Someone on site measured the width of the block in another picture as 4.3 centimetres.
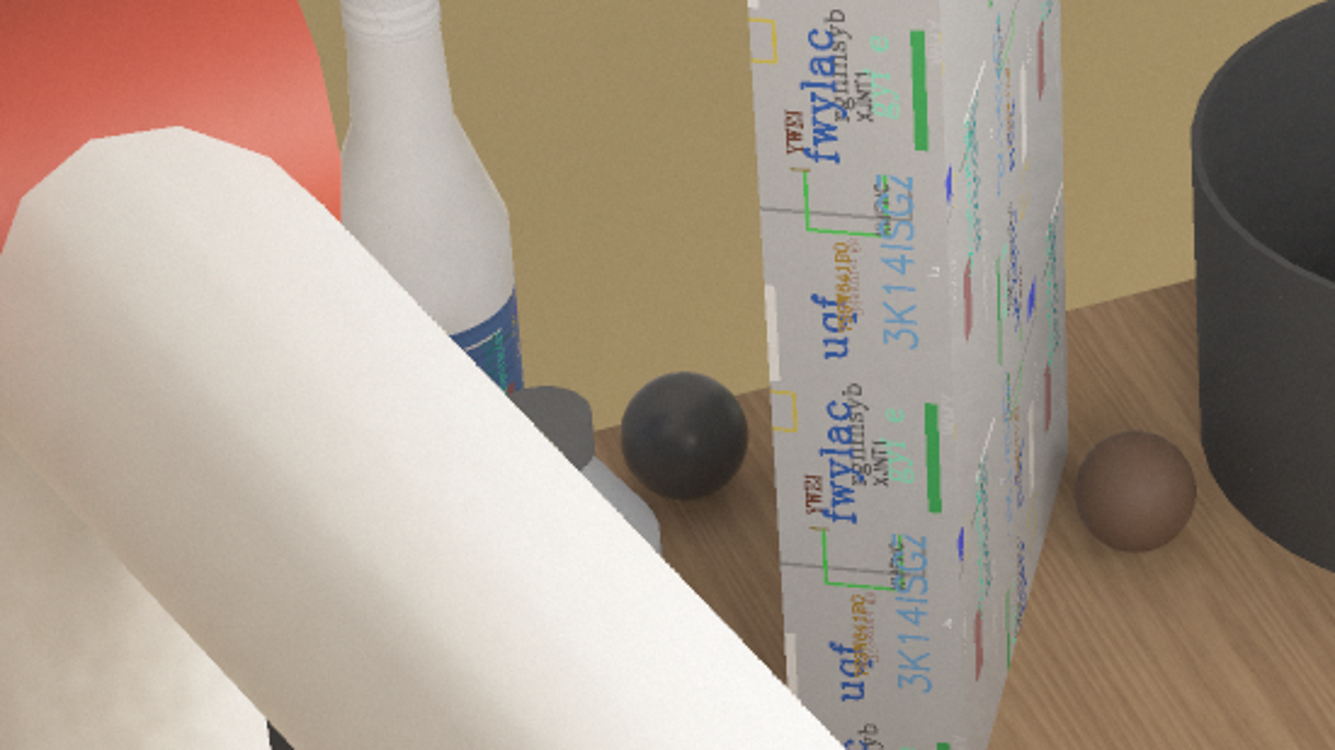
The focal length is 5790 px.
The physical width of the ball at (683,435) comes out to 4 centimetres.
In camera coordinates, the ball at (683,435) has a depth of 190 centimetres.
